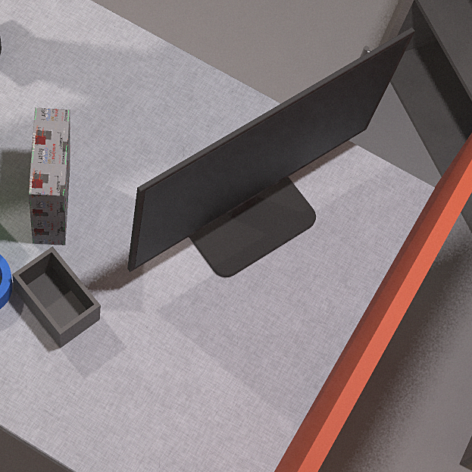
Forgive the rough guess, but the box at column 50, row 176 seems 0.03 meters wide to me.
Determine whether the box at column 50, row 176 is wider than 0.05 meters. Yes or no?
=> Yes
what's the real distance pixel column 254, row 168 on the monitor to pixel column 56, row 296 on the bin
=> 0.41 meters
